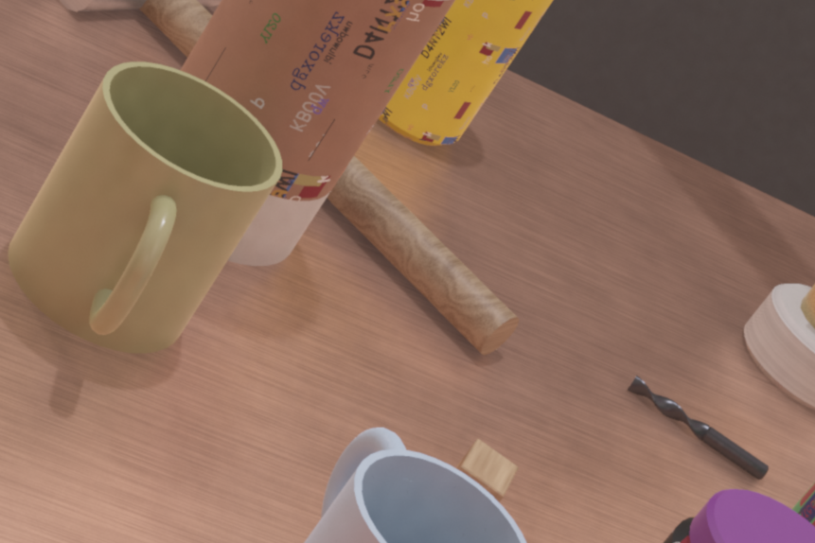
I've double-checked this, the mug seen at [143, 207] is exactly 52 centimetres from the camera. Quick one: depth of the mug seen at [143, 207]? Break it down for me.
Depth = 52.0 cm (your figure)
No estimate is needed, so the answer is 52.0 cm.
